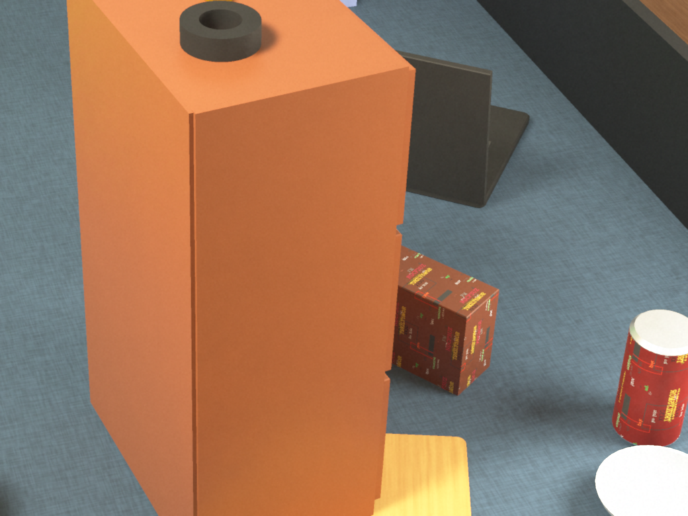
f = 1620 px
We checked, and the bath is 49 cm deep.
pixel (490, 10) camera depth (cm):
225
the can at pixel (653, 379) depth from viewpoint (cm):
149
